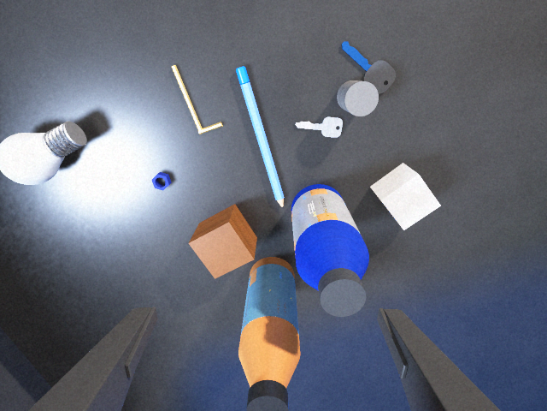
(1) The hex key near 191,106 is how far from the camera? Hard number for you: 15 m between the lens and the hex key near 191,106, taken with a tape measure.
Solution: That 15 m doesn't fit this picture. I'd estimate 0.313 m.
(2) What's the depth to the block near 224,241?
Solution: 0.318 m
